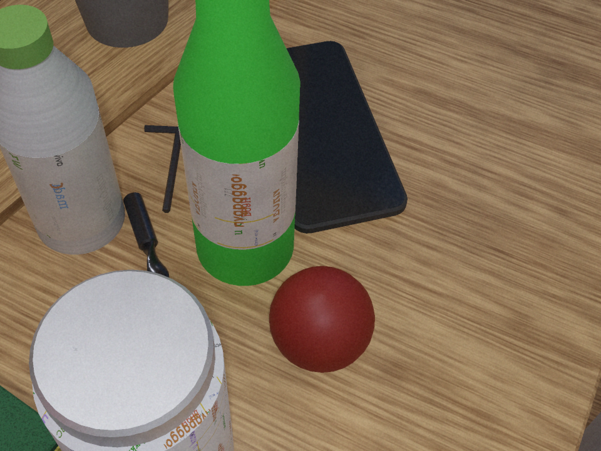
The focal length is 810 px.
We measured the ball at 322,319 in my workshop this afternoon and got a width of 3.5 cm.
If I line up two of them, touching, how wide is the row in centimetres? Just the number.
7
